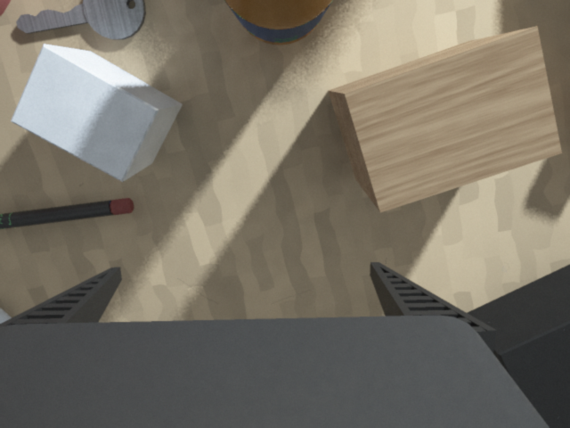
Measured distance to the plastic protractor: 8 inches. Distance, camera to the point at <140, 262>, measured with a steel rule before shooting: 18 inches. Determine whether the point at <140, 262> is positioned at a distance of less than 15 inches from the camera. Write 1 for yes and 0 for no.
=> 0
